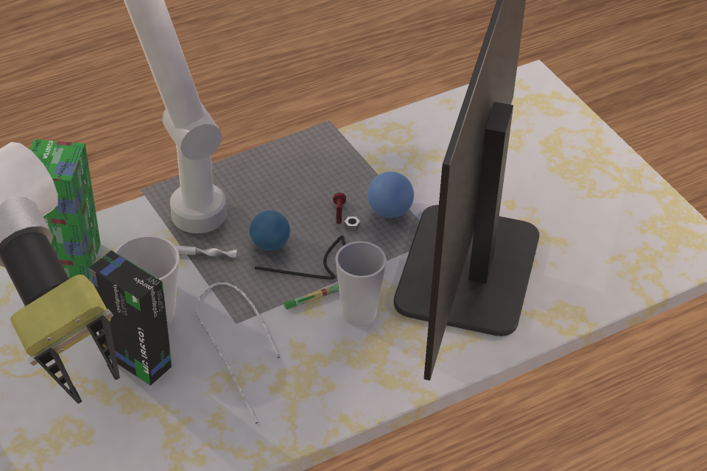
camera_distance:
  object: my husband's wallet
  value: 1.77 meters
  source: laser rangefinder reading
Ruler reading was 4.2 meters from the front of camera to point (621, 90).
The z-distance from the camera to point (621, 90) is 4.2 meters.
